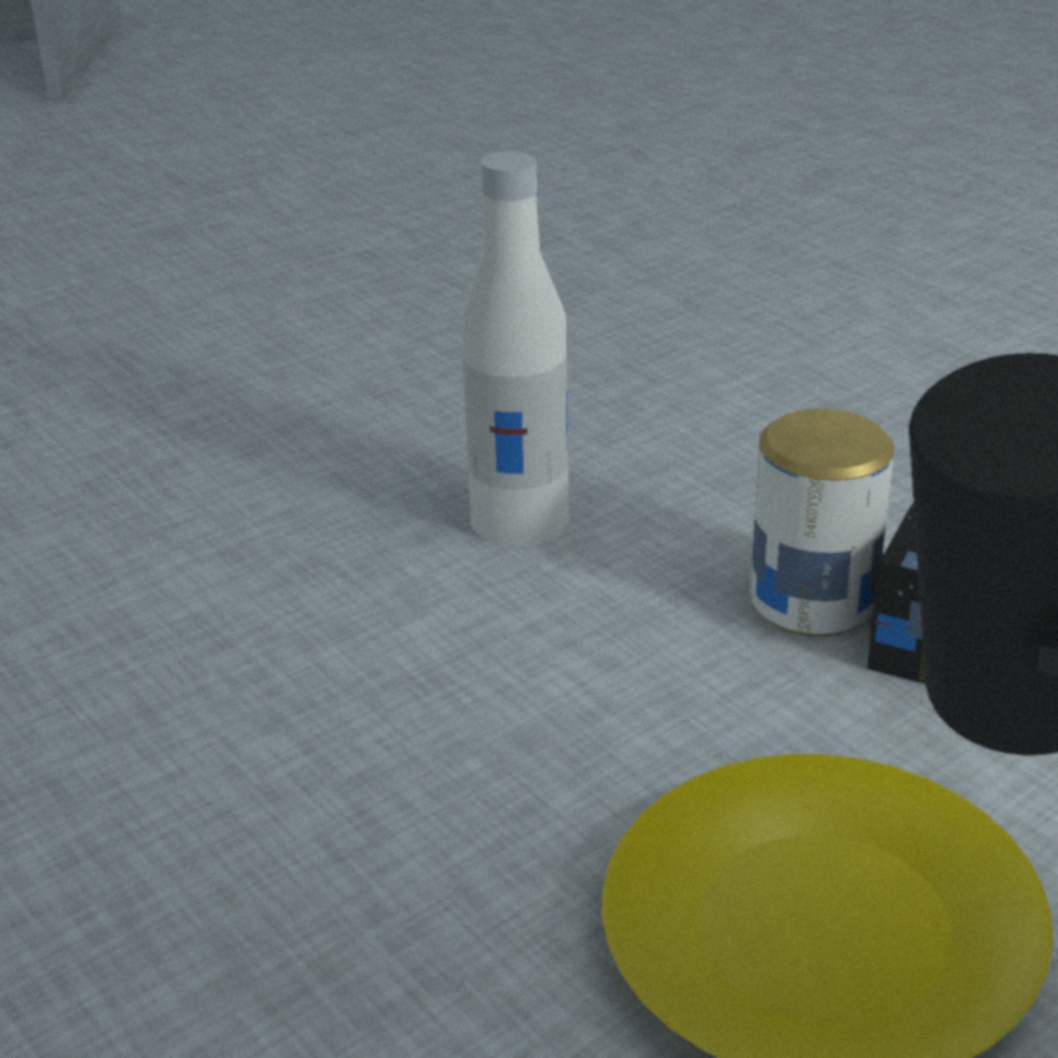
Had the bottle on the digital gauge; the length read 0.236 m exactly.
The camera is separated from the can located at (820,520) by 0.881 m.
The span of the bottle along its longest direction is 0.236 m.
